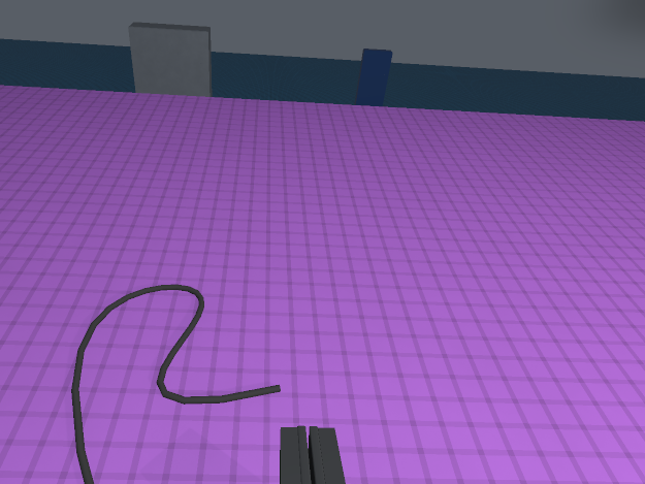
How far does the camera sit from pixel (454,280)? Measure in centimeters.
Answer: Close to 46.3 cm.
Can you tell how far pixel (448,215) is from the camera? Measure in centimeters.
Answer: I'd estimate 55.9 cm.
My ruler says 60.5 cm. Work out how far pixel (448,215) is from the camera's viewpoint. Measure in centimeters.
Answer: No need to estimate: it's 60.5 cm.
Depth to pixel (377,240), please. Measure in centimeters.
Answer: It's 54.2 cm away.
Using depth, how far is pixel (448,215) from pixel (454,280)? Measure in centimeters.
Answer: It comes to 12.8 cm.
